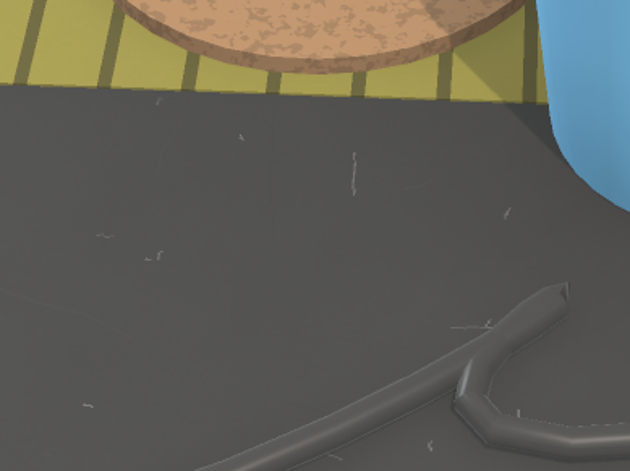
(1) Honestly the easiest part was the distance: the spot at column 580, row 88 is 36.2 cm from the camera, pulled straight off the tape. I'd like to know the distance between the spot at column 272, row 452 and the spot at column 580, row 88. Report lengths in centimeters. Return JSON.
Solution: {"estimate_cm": 8}
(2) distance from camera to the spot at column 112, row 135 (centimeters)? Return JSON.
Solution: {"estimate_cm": 39.4}
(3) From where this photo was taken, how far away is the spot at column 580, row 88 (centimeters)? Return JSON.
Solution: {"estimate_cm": 36.2}
